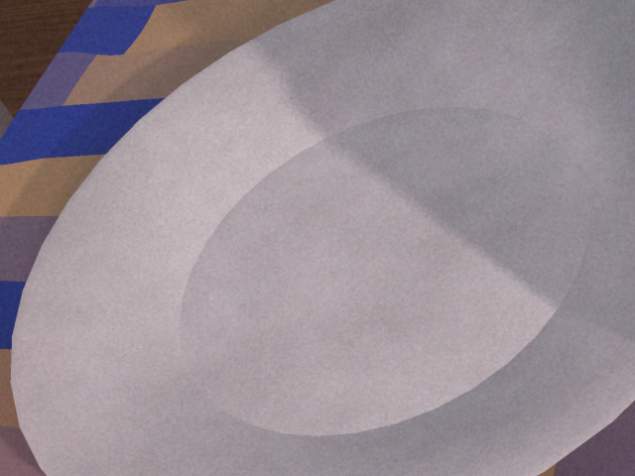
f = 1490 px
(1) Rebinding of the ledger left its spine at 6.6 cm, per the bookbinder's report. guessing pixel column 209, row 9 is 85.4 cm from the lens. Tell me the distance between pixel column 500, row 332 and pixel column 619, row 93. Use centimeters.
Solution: Approx. 7.3 cm.
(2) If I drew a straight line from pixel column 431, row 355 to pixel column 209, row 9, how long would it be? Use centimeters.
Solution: Approx. 19.7 cm.
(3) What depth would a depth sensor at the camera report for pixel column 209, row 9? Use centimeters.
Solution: Approx. 50.3 cm.
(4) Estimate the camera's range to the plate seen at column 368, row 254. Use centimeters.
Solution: Approx. 38.1 cm.
